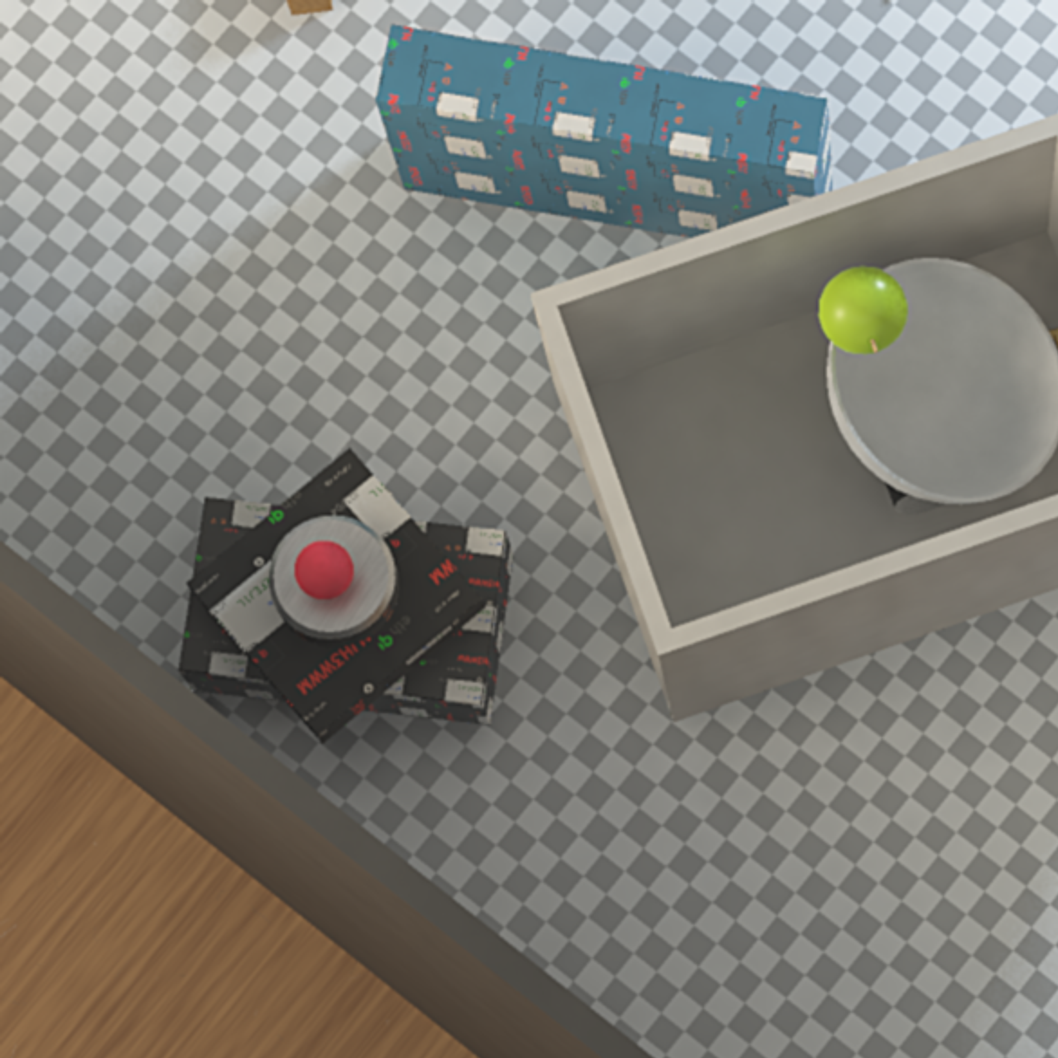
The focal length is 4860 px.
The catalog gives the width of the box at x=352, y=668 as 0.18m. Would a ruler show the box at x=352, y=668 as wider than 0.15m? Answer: yes
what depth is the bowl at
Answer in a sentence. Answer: The depth of the bowl is 4.19m.
